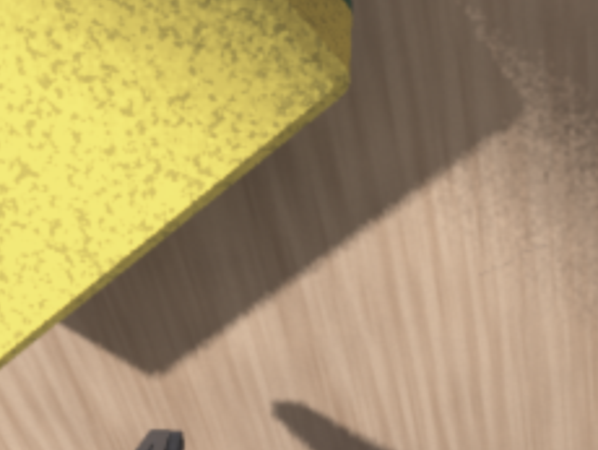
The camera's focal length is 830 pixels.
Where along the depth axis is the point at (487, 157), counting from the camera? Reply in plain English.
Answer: About 144mm from the camera.
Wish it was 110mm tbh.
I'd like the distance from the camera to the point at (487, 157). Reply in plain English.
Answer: I'd estimate 144mm.
